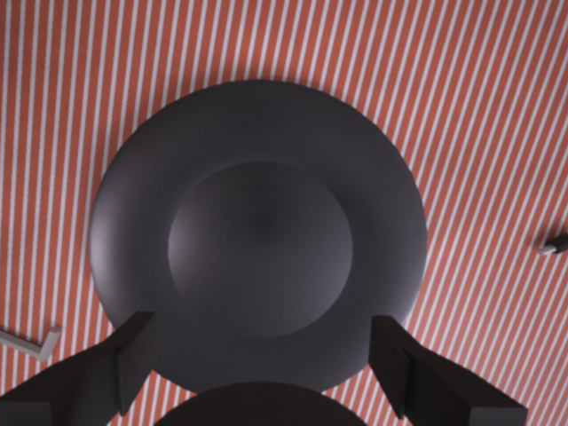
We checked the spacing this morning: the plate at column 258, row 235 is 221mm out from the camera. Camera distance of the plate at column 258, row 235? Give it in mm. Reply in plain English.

221mm from the camera.

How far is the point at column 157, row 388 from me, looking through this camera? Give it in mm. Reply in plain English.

The depth is 241mm.

